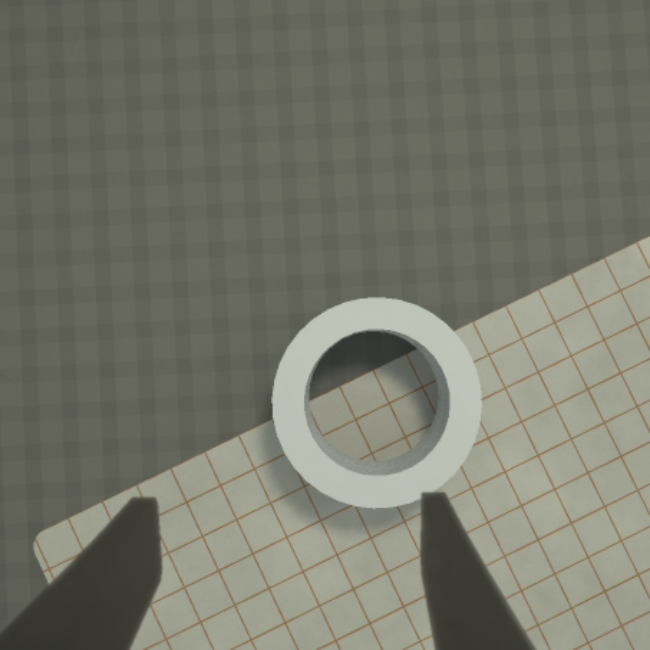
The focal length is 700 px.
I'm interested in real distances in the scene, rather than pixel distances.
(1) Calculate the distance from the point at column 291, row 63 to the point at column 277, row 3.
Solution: 38 mm
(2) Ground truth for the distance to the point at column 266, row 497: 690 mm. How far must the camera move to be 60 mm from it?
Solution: 630 mm
